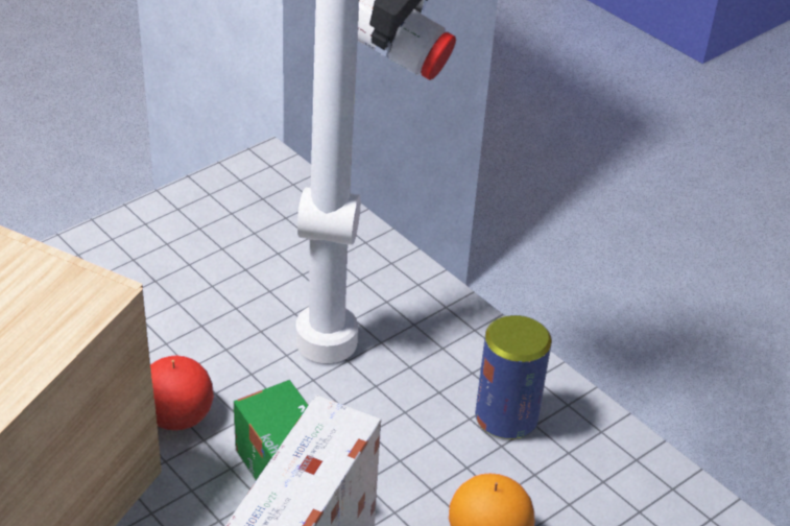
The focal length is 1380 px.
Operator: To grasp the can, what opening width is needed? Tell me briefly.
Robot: I'd put it at 0.06 metres.
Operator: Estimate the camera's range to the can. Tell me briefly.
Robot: Roughly 1.36 metres.
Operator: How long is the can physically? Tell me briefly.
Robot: Somewhere around 0.13 metres.
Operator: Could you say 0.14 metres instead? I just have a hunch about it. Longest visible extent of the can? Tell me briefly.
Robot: About 0.13 metres.
